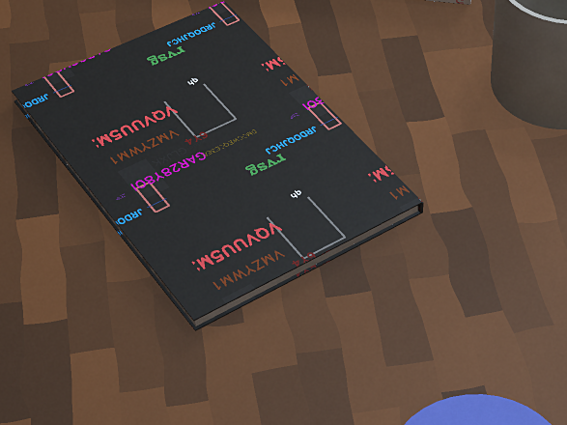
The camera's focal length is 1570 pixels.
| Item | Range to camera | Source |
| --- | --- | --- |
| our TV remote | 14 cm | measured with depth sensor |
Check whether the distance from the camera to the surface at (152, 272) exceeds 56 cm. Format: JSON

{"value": true}

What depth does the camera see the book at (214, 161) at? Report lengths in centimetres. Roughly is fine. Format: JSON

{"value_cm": 92}

